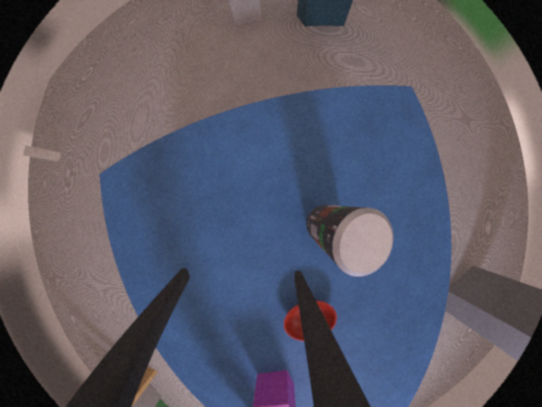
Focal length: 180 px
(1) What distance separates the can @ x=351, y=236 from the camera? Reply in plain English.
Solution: Somewhere near 11.7 centimetres.
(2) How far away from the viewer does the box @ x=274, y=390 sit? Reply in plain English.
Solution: Roughly 20.5 centimetres.
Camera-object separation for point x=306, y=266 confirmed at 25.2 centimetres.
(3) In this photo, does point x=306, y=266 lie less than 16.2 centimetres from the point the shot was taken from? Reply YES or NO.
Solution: NO
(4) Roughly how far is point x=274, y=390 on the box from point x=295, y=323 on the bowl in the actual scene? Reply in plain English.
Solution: 15.4 centimetres
